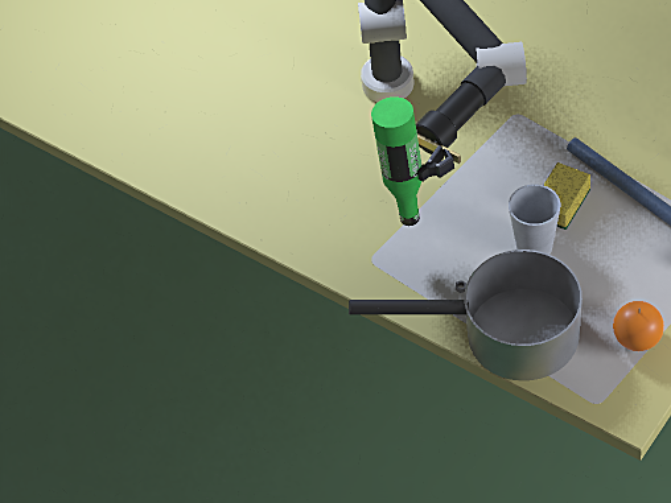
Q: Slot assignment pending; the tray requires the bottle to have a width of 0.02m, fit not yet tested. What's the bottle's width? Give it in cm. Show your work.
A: Distance ≈ 287.1 cm
Edge pixels: (380, 164), (421, 157)
Span in the image = √((421 - 380)² + (164 - 157)²) = 42 px
Focal length ≈ 2000 px
Actual span = distance · span in the image / focal length = 287.1 · 42 / 2000 = 6.0 cm
